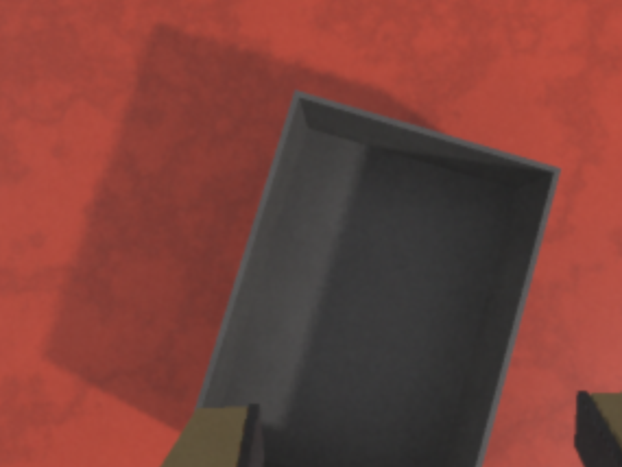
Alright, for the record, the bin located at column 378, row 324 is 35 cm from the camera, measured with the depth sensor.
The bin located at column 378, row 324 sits 35 cm from the camera.
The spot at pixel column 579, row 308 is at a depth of 34.8 cm.
